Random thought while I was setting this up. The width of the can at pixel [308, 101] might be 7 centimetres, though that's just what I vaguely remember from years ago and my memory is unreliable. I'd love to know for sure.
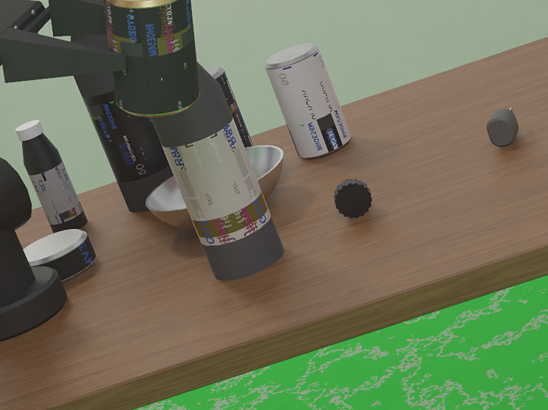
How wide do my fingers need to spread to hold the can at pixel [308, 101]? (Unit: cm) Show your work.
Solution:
Distance from the camera ≈ 218.5 cm
Opposite edges: (281, 111), (334, 91)
Size in the image = √((334 − 281)² + (111 − 91)²) = 57 px
Focal length ≈ 1910 px
Physical size = distance from the camera × size in the image ÷ focal length = 218.5 × 57 ÷ 1910 = 6.5 cm
